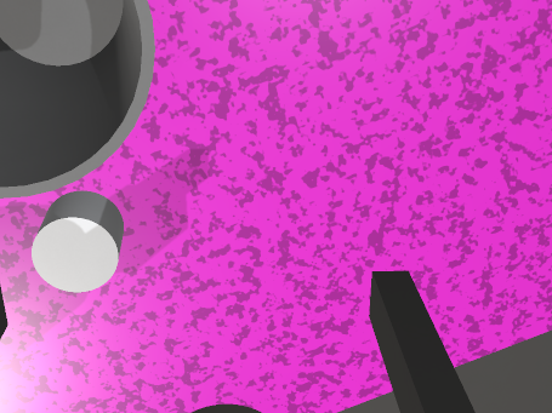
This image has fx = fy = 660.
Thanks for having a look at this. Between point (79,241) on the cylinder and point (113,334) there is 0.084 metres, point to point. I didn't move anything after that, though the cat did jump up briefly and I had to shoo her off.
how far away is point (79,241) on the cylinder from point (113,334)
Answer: 0.084 metres
